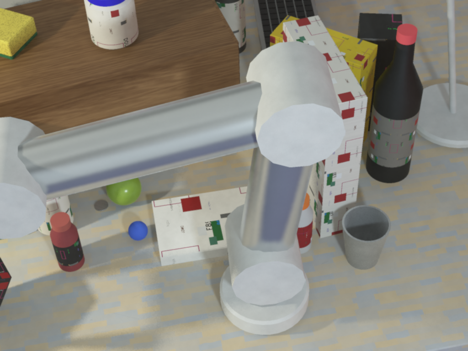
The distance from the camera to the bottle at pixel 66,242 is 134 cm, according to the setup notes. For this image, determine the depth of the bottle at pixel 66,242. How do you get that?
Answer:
Distance from the camera = 134.0 cm (from the question)
No estimate is needed, so the answer is 134.0 cm.
